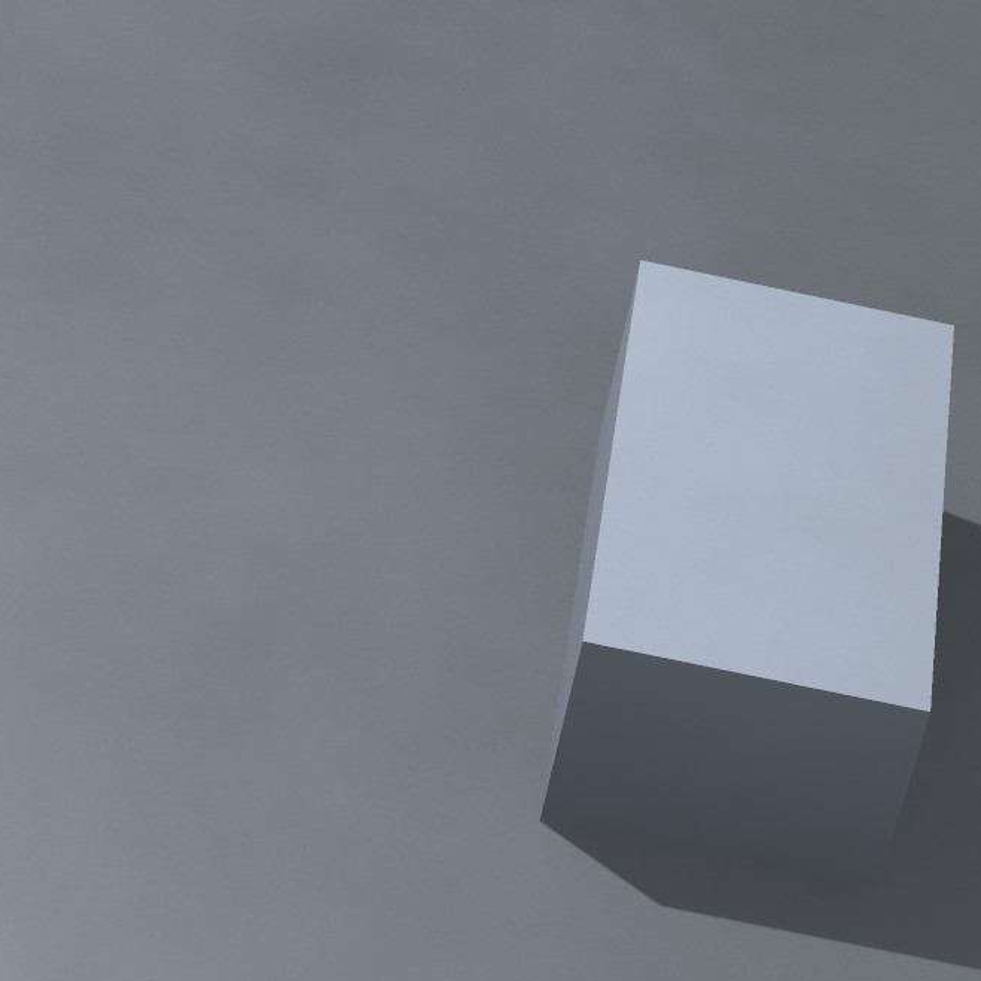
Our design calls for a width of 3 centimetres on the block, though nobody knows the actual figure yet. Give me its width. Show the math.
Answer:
Distance ≈ 72.1 cm
Endpoints: (584, 539), (935, 609)
Size in pixels = sqrt((935 - 584)^2 + (609 - 539)^2) = 358 px
Focal length ≈ 4810 px
Real size = distance * size in pixels / focal length = 72.1 * 358 / 4810 = 5.4 cm
